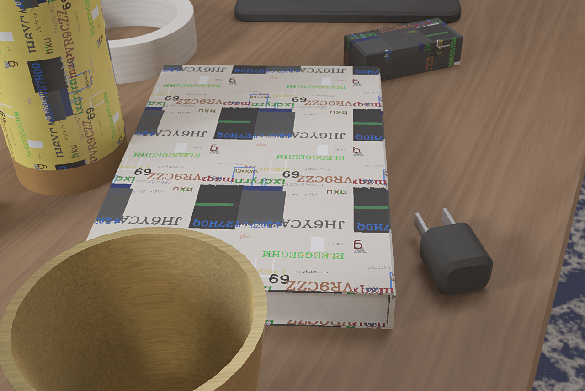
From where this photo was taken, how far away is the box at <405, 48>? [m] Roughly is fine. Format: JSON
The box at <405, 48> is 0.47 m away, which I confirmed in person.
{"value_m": 0.47}
